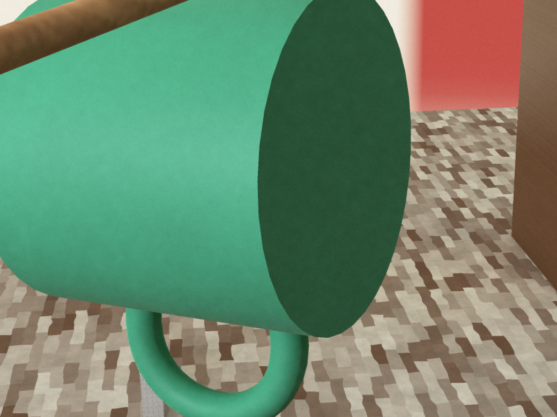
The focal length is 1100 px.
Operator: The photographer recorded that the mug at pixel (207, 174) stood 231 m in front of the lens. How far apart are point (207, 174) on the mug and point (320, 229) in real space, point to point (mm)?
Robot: around 35 millimetres
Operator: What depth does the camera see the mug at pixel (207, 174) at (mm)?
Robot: I think there's been a mix-up: it looks like 231 millimetres, not 231 m.
